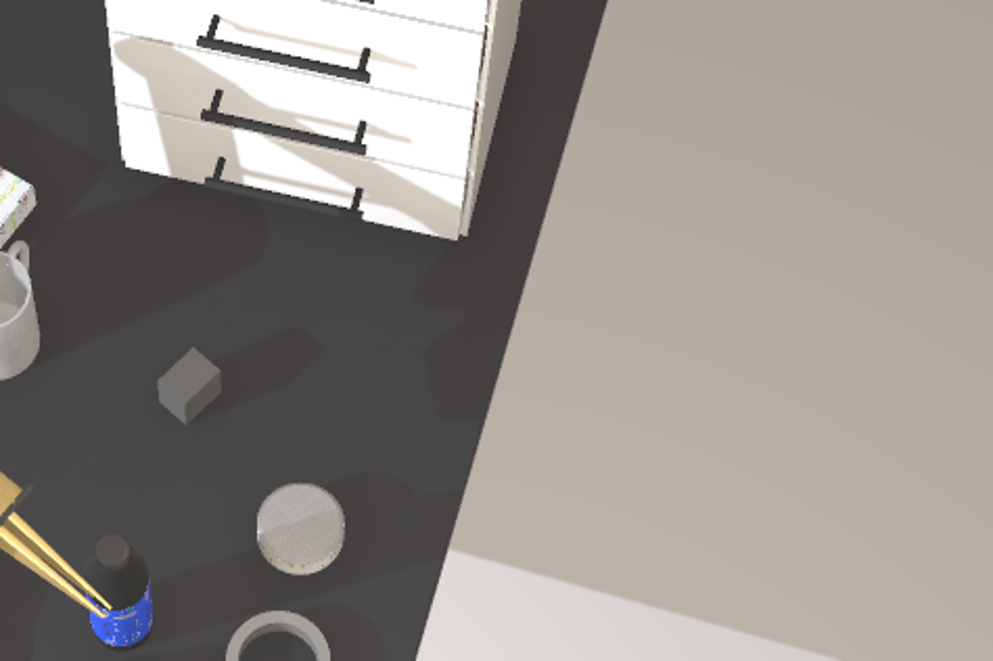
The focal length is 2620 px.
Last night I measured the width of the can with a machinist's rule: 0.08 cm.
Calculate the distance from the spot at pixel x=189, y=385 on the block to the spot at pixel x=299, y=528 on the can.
0.18m.
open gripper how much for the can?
It looks closer to 0.08m, so I'd double-check that 0.08 cm.
